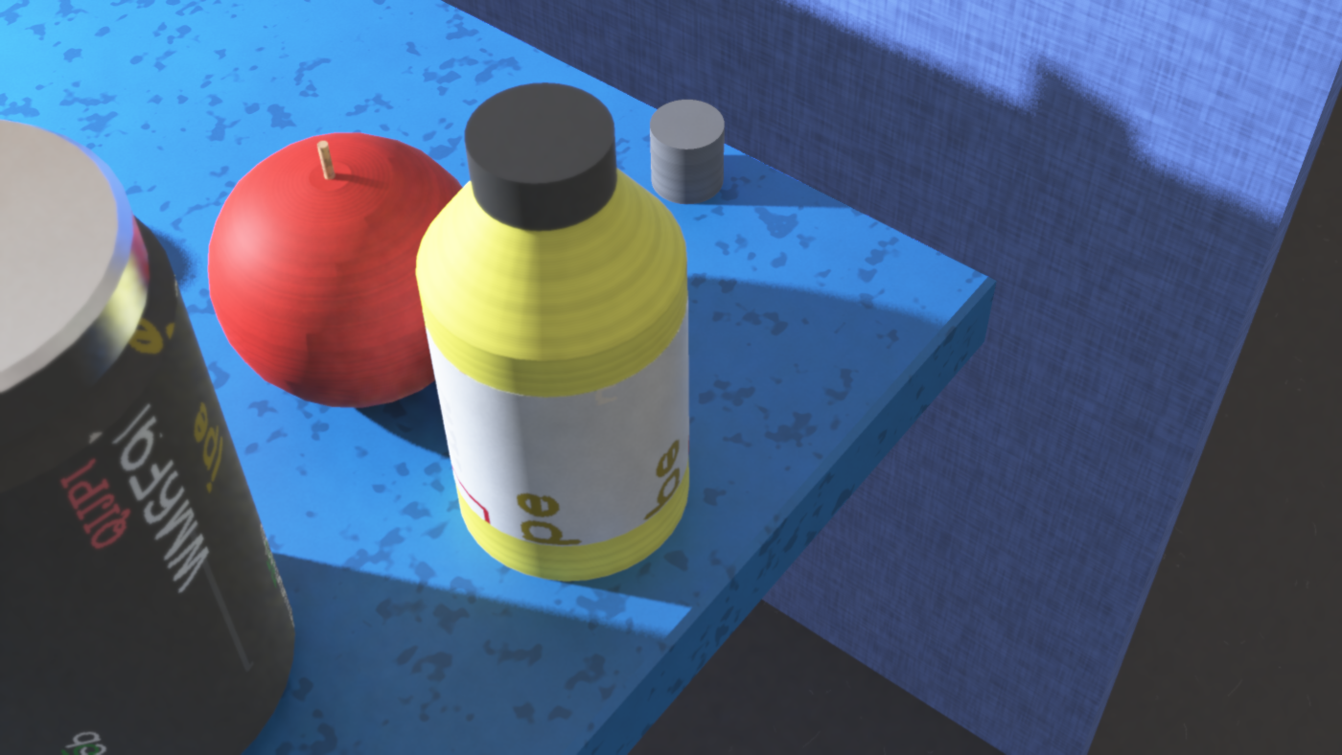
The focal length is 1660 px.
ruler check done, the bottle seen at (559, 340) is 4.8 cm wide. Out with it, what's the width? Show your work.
True span = 4.8 cm (as stated)
There's nothing to calculate: the width is 4.8 cm.
